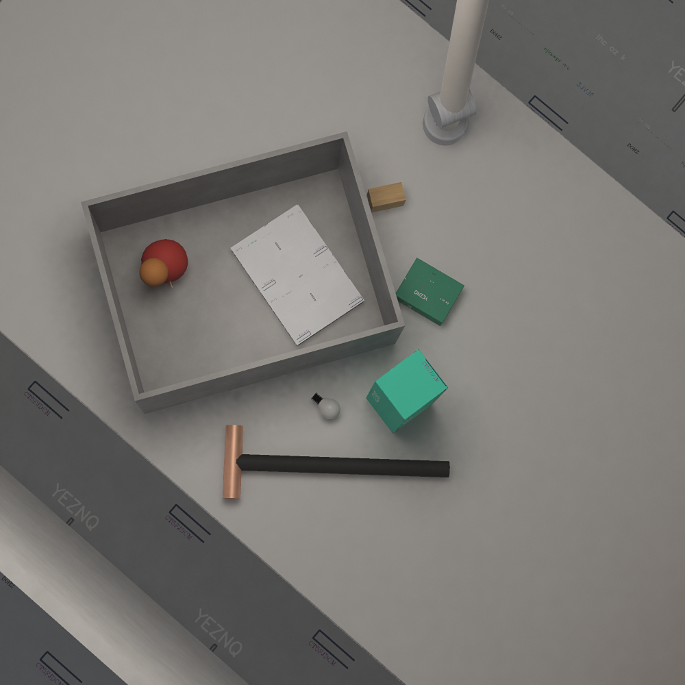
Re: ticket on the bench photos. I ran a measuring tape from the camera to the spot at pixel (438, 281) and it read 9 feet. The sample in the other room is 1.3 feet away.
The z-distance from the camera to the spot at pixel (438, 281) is 9 feet.
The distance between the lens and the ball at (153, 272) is 8.6 feet.
